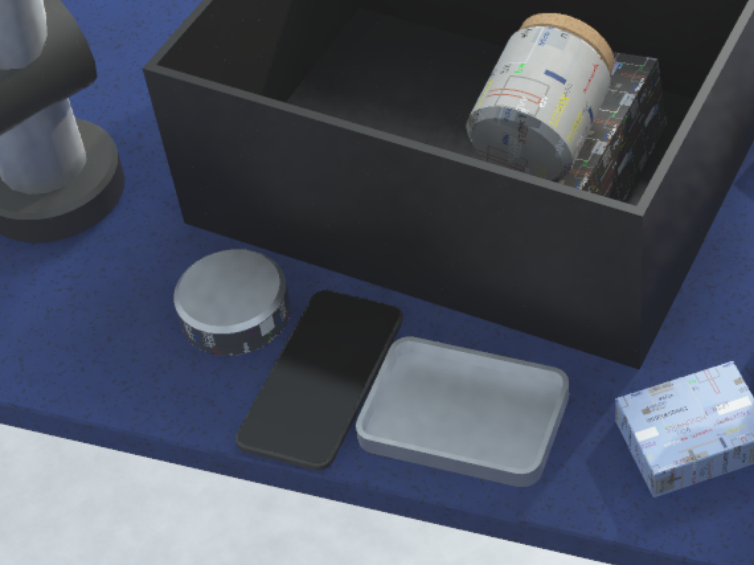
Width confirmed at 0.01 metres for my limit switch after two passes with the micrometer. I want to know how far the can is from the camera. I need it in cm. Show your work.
Real span ≈ 8.2 cm
Endpoints: (179, 315), (286, 289)
Span in the image = √((286 - 179)² + (315 - 289)²) = 110 px
Focal length ≈ 1690 px
Depth = focal length · real span / span in the image = 1690 · 8.2 / 110 = 126.0 cm
